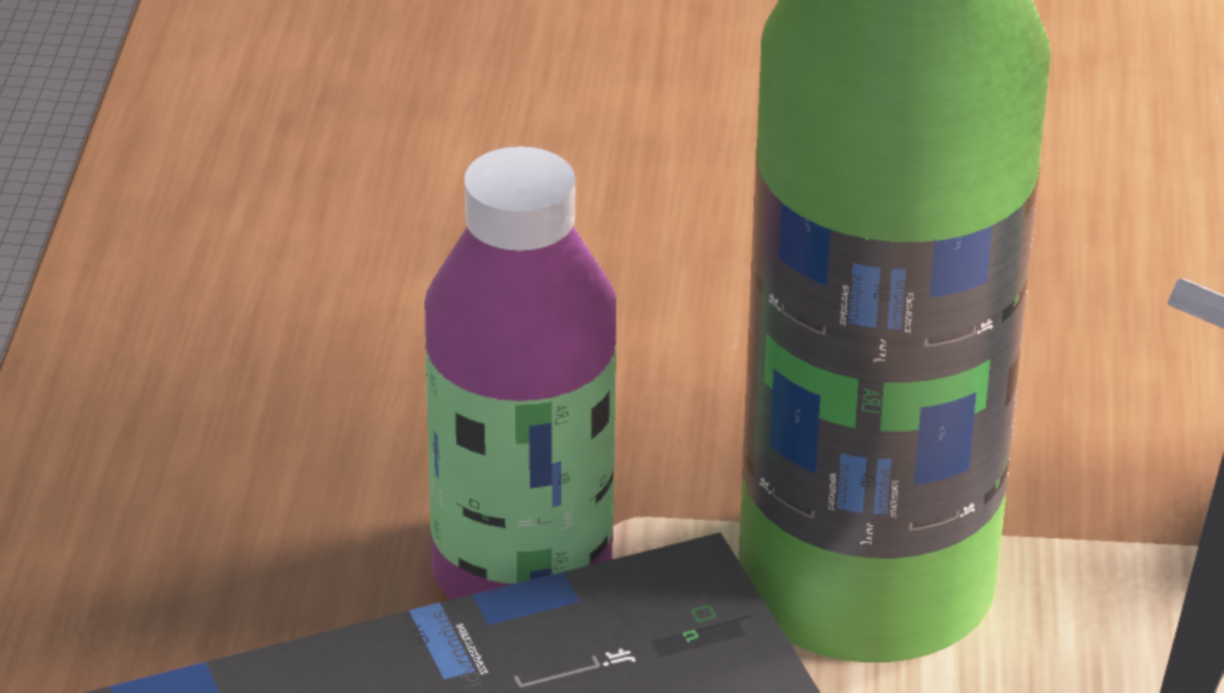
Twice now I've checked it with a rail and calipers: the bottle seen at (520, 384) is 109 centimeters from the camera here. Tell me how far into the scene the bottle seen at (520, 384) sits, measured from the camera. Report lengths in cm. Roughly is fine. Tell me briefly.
In camera coordinates, the bottle seen at (520, 384) has a depth of 109 centimeters.
